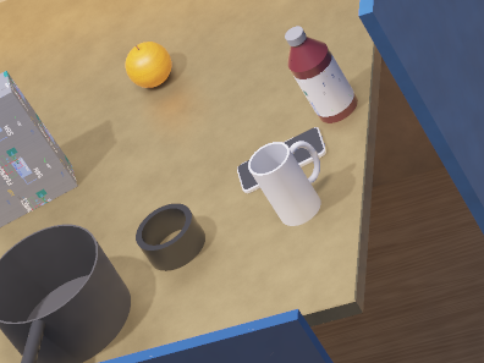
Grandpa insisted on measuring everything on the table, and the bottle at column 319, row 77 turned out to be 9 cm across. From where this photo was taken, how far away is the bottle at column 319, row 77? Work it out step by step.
True span ≈ 9.0 cm (from the question)
Edge pixels: (300, 84), (335, 62)
Span in the image = √((335 − 300)² + (84 − 62)²) = 41 px
Focal length ≈ 2820 px
Depth = focal length × true span / span in the image = 2820 × 9.0 / 41 = 619.0 cm
